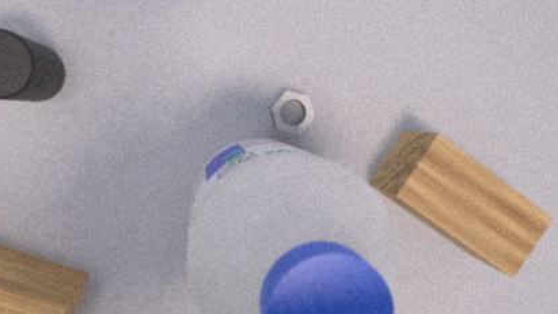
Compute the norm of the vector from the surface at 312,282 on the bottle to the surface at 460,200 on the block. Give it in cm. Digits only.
15.2
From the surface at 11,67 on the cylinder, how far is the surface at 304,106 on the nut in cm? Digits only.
13
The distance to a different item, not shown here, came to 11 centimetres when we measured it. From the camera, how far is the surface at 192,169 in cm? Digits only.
28.8
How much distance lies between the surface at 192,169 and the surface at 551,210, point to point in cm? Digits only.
19.7
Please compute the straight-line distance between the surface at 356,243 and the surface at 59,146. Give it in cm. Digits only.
17.9
